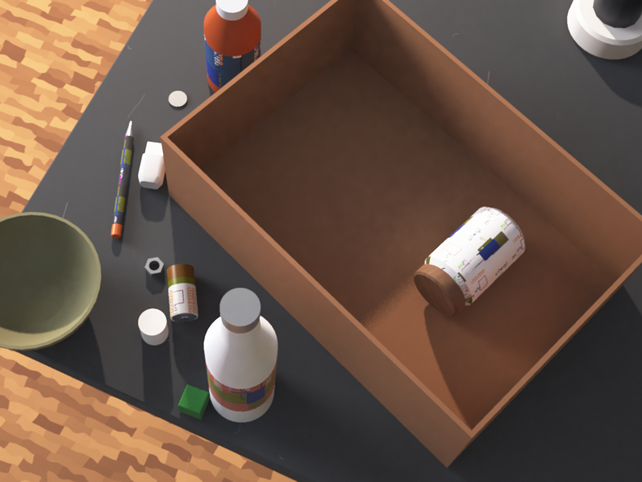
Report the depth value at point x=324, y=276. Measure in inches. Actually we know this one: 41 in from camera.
41 in.
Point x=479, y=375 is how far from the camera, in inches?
40 in.
